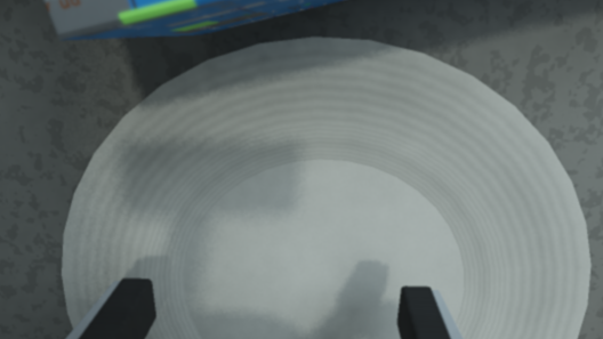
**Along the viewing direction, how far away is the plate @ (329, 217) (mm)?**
162 millimetres.

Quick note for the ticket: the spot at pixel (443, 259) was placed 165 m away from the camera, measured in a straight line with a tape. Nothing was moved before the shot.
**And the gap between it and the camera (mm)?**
That 165 m doesn't fit this picture. I'd estimate 165 millimetres.

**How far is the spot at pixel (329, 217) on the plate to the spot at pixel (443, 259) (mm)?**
48 millimetres.

